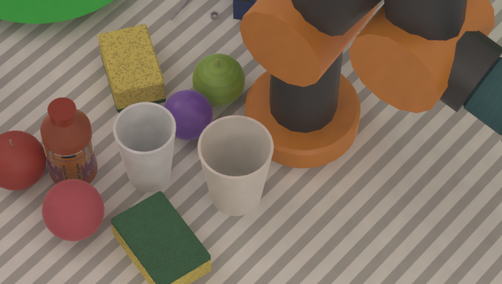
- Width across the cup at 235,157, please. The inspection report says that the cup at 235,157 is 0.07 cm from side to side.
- I think there's been a mix-up: it looks like 0.07m, not 0.07 cm.
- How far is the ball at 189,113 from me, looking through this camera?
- around 1.47m
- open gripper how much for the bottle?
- around 0.05m
